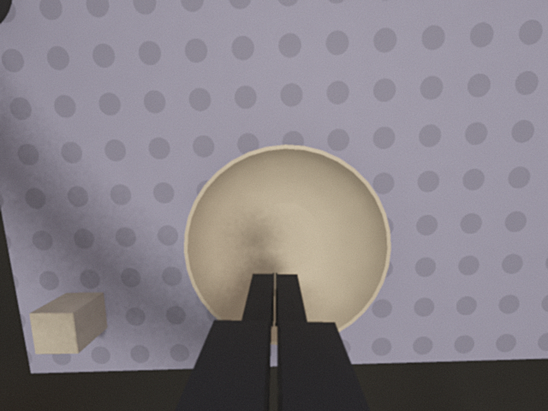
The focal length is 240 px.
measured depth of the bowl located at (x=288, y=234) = 10in
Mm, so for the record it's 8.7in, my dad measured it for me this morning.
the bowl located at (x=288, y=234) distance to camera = 8.7in
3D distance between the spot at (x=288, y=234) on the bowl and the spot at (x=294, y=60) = 5.9in
